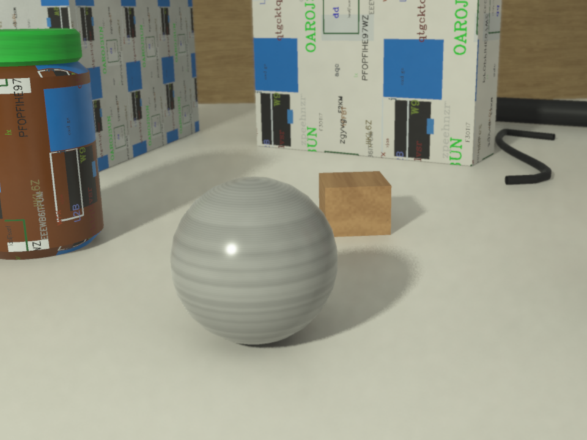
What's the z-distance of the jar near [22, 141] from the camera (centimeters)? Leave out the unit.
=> 33.6
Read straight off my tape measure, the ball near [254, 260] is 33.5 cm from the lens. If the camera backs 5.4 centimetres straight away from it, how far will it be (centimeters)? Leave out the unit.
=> 38.9
